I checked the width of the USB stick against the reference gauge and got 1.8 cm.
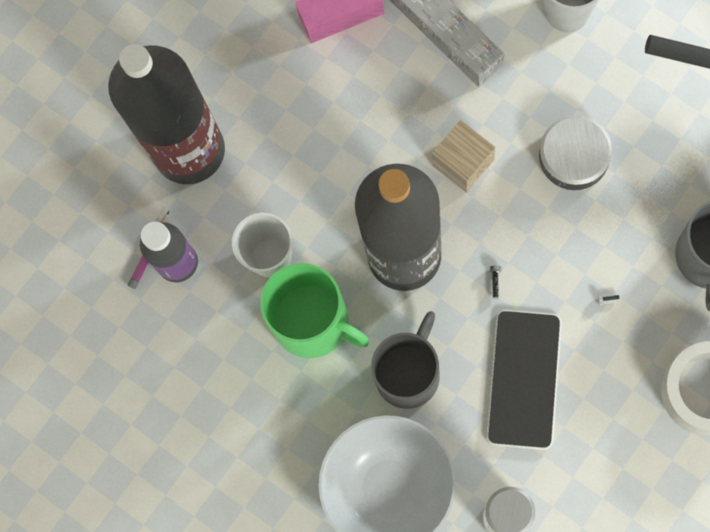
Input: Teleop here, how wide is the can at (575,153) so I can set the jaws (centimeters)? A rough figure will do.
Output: around 8 cm
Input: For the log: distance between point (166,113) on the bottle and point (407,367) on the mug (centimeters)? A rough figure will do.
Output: around 41 cm
